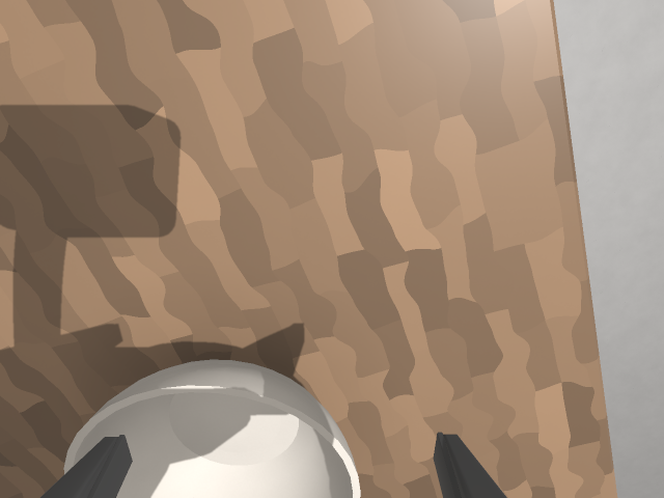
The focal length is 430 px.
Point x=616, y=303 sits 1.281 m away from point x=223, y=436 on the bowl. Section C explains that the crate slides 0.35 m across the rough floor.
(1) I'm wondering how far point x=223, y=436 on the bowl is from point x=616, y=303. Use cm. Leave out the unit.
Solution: 128.1
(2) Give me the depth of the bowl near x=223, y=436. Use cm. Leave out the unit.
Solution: 20.8
